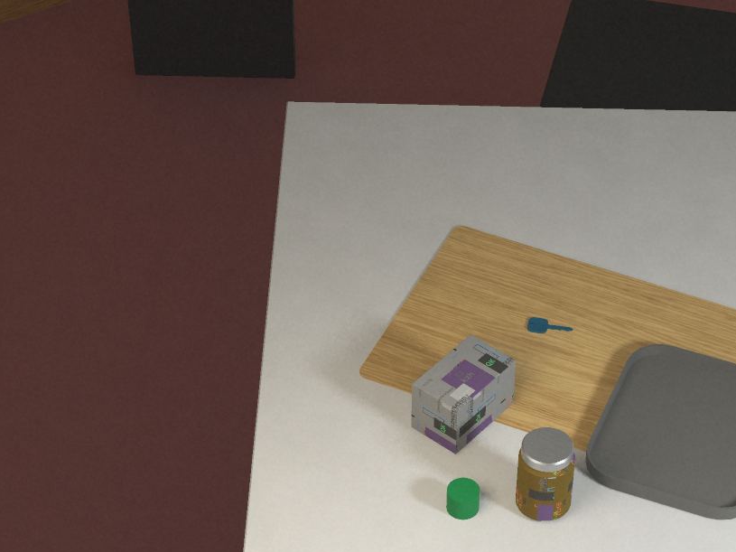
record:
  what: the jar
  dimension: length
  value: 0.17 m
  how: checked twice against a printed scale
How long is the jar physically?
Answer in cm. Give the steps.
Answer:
Actual size = 17.0 cm (as stated)
So the length is 17.0 cm.
